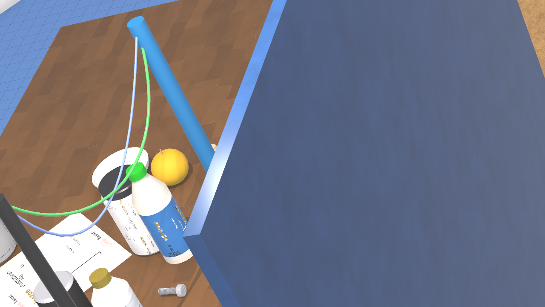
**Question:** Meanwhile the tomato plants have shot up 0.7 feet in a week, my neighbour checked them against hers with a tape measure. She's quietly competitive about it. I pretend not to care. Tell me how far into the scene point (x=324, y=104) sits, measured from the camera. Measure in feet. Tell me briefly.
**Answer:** The camera is 6 feet from point (x=324, y=104).

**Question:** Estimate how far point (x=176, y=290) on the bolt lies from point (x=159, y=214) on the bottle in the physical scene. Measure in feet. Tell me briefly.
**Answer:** The distance is about 0.4 feet.

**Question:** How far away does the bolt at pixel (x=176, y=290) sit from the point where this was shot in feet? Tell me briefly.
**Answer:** Estimated at 7.3 feet.

